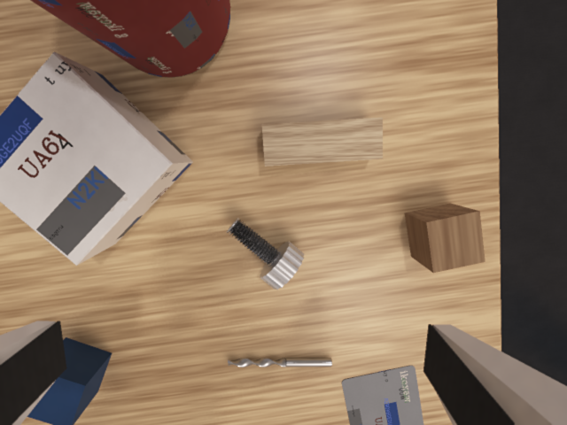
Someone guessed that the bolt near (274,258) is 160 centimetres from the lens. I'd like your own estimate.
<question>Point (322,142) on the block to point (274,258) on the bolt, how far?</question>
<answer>About 7.4 centimetres</answer>
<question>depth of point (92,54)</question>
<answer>About 18.9 centimetres</answer>
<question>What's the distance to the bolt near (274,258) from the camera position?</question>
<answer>About 19.4 centimetres</answer>
